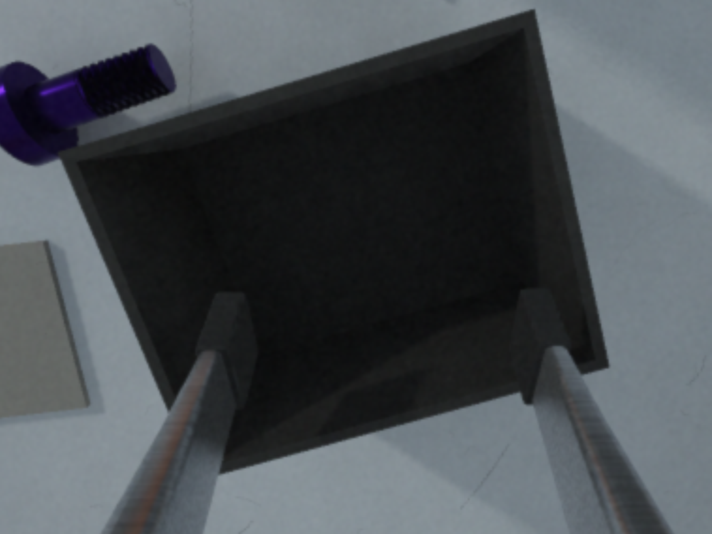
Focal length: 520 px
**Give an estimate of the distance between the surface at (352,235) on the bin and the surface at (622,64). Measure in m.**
0.111 m

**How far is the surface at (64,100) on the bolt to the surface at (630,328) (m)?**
0.209 m

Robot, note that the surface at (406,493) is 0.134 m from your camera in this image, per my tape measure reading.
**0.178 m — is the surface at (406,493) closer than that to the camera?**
Yes

